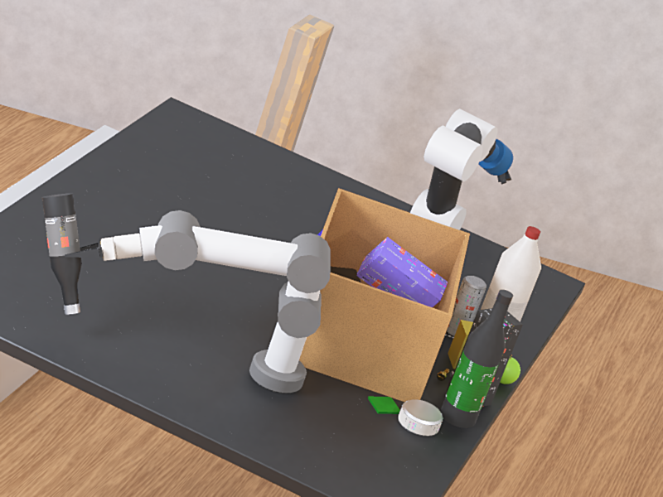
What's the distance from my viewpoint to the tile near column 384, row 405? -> 429 cm
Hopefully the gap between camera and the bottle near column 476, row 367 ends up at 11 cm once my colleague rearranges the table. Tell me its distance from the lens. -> 425 cm
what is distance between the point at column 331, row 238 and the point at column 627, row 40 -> 255 cm
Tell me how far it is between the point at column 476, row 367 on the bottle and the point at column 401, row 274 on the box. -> 32 cm
